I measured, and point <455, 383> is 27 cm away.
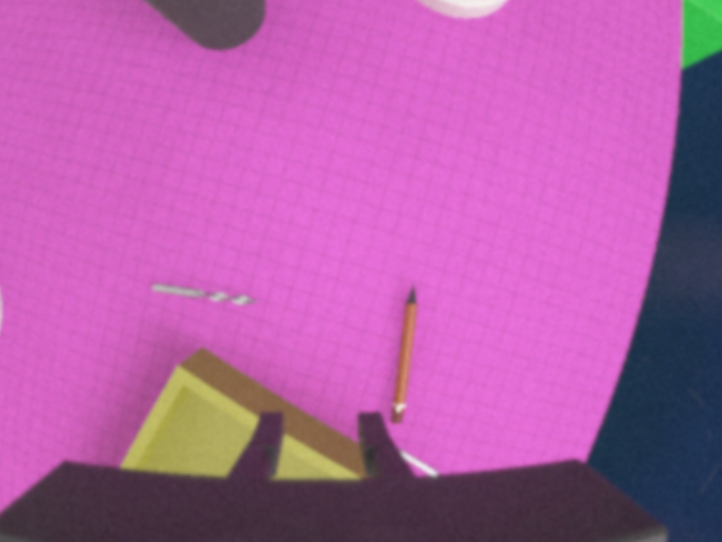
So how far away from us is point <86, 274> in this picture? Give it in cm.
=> 25.4 cm.
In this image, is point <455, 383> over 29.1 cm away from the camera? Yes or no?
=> No.
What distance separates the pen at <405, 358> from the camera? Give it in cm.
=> 26 cm.
